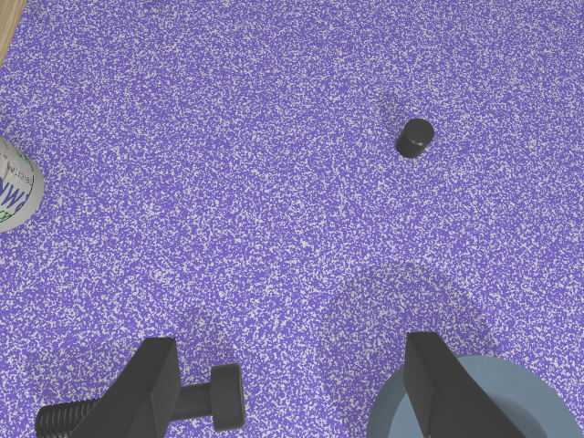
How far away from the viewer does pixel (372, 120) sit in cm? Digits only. 34.1
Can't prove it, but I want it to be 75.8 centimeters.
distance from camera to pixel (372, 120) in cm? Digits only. 34.1
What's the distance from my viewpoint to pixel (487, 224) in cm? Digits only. 32.1
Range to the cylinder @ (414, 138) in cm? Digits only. 31
